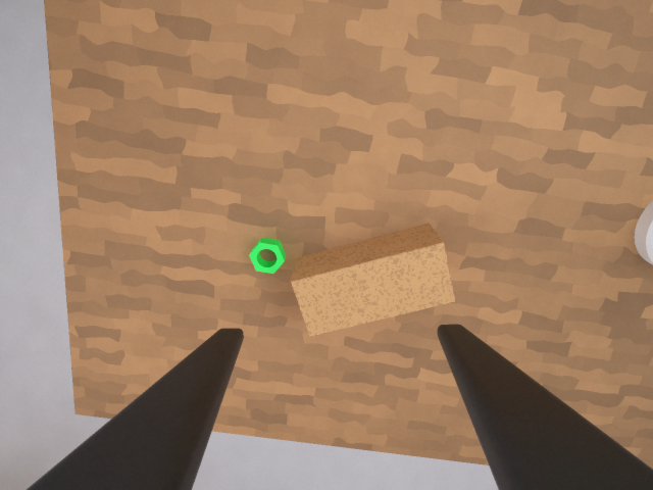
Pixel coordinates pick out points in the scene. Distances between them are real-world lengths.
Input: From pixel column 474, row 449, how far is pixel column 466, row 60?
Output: 466 mm
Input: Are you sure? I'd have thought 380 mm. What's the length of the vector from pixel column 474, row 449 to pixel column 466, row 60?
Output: 466 mm
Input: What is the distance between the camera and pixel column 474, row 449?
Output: 538 mm
